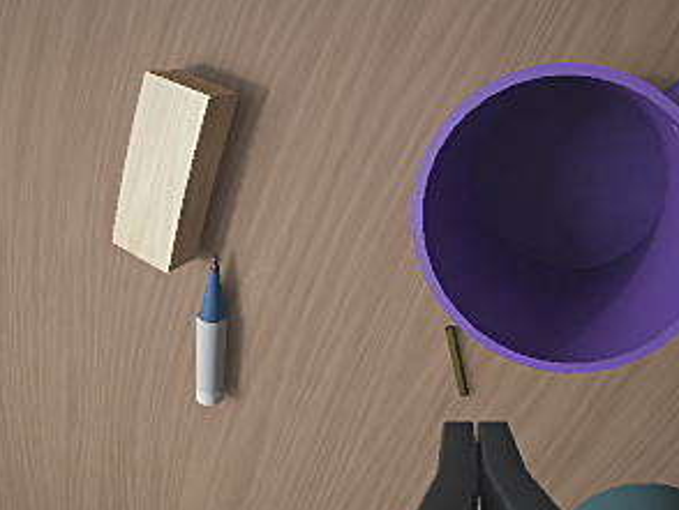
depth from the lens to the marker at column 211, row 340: 0.28 metres.
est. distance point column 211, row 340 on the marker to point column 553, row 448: 0.18 metres.
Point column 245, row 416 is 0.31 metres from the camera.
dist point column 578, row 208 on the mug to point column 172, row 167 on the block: 0.17 metres.
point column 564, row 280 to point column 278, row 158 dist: 0.14 metres.
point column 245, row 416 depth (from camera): 0.31 metres.
